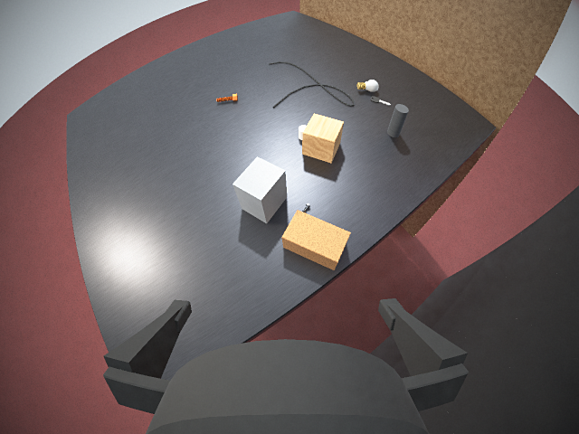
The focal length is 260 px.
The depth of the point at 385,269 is 1124 mm.
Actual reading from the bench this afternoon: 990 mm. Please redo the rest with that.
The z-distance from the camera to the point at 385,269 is 990 mm.
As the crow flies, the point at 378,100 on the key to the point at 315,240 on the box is 342 mm.
